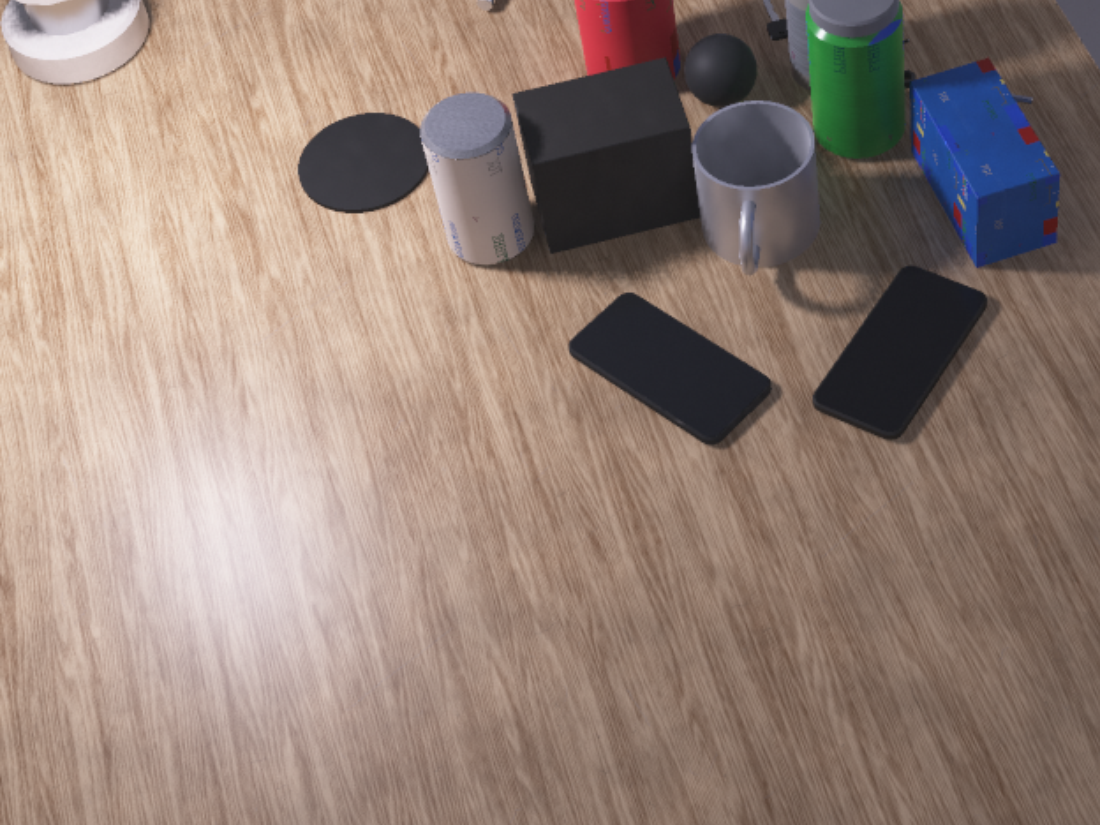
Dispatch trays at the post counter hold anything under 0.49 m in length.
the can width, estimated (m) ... 0.06
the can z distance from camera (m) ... 1.61
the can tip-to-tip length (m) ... 0.13
